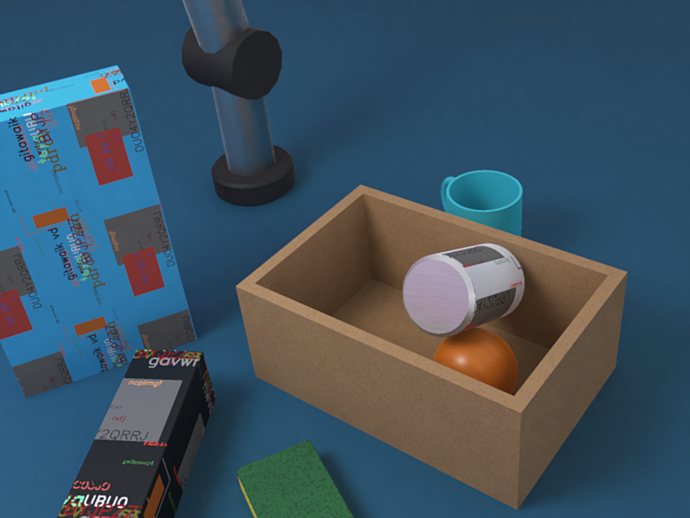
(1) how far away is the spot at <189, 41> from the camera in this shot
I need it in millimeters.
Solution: 1069
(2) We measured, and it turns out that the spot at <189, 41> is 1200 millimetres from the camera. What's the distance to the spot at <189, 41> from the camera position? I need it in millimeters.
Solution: 1200
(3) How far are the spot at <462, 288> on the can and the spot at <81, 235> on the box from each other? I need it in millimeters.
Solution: 407
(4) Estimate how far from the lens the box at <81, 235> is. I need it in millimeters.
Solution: 934
